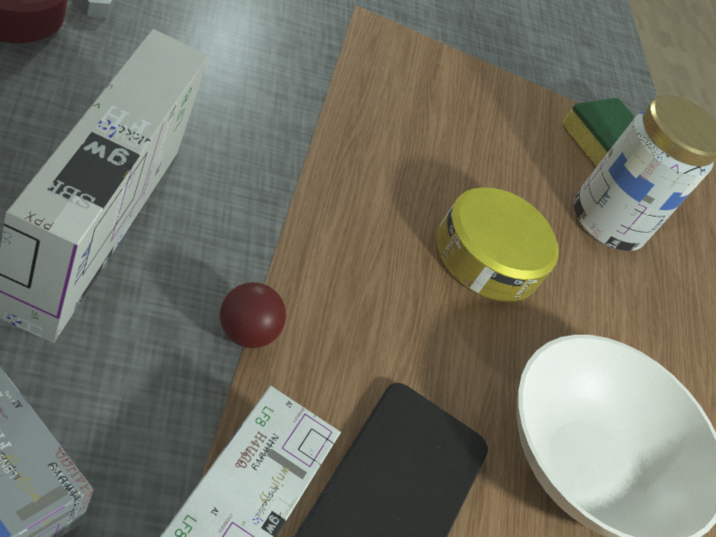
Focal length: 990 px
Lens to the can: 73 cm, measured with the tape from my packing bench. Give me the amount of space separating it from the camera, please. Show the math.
Depth = 73.0 cm (as stated)
So the depth is 73.0 cm.
